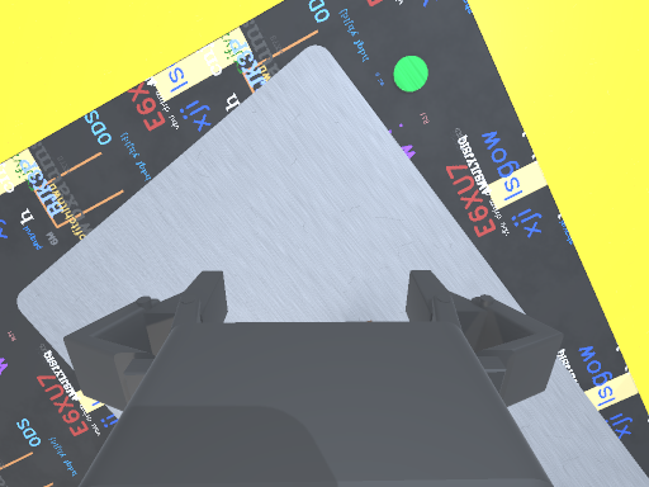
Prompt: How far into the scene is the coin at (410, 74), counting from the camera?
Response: 25.4cm

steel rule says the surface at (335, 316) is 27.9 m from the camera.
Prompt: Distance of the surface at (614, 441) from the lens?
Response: 28.7cm

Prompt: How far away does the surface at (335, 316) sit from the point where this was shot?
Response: 27.9 m can't be right. It looks like about 27.9cm.

